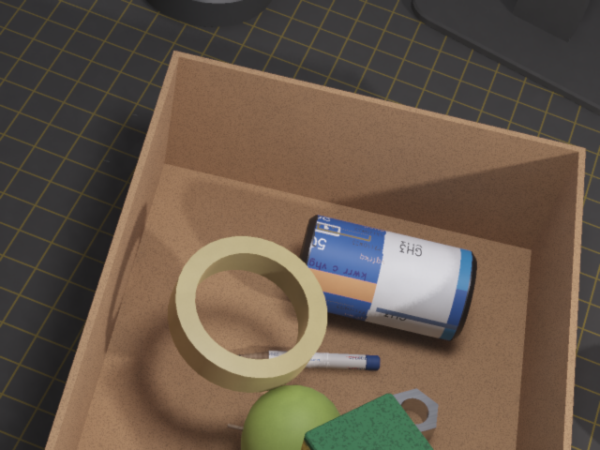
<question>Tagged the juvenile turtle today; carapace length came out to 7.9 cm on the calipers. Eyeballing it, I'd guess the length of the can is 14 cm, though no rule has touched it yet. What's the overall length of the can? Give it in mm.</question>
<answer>123</answer>
